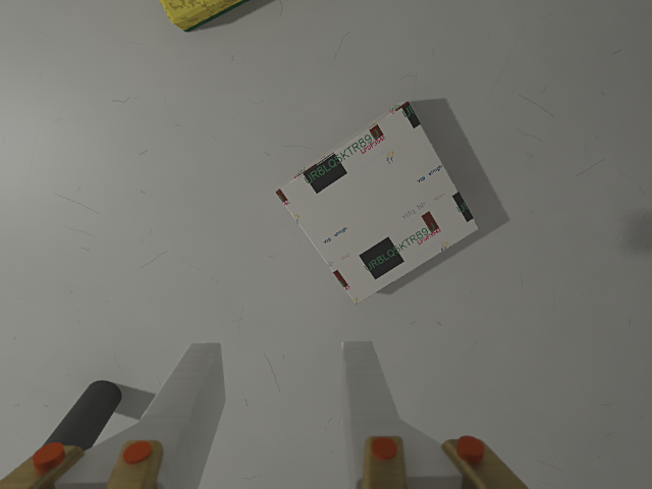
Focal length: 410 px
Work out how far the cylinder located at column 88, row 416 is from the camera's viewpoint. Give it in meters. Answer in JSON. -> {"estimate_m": 0.266}
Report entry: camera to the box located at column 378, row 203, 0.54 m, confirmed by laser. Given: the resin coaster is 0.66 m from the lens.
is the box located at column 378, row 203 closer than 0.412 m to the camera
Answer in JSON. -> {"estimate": false}
